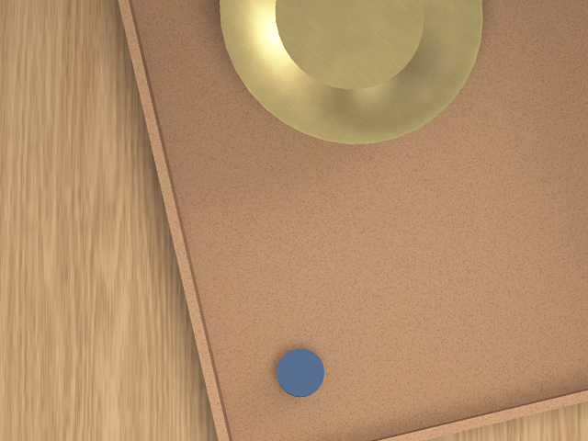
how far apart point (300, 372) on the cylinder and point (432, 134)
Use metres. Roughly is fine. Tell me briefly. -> Roughly 0.23 meters in a straight line.
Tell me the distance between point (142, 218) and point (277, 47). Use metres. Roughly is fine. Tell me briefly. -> About 0.18 meters, straight-line.
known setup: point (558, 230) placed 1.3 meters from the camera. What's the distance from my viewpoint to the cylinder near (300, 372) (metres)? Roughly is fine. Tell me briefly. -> 1.26 meters.
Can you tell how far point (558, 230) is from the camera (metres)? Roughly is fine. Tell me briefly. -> According to the information above, 1.3 meters.
